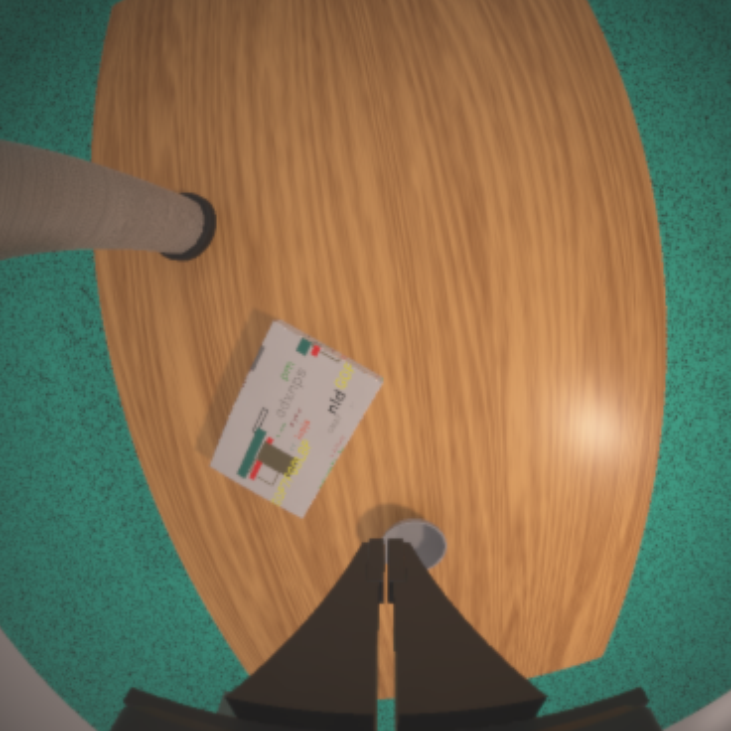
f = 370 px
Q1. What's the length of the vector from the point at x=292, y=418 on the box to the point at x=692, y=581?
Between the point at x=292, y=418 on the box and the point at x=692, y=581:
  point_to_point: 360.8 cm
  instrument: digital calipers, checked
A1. 360.8 cm.

